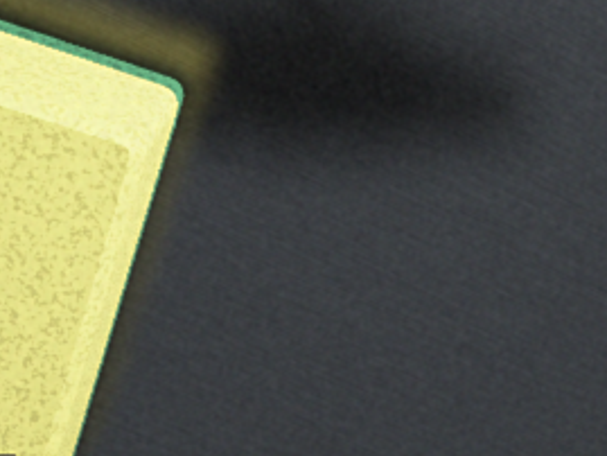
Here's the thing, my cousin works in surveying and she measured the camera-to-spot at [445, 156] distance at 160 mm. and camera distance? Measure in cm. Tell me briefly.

It's 16 centimetres away.

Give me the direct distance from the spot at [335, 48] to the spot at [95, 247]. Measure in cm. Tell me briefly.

5.5 centimetres

